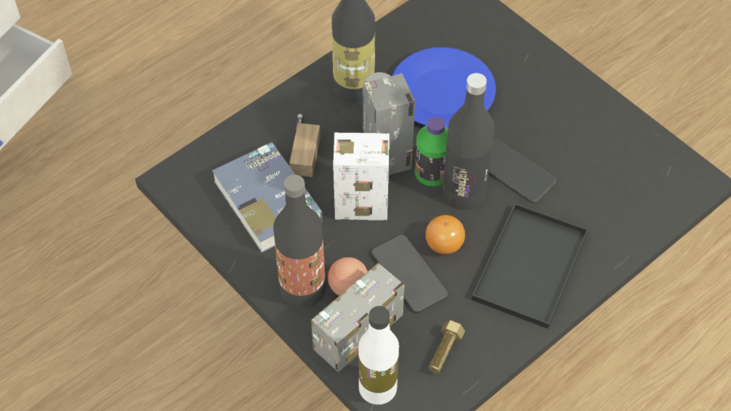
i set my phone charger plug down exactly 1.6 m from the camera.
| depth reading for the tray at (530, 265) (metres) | 2.08 |
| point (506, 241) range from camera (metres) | 2.11 |
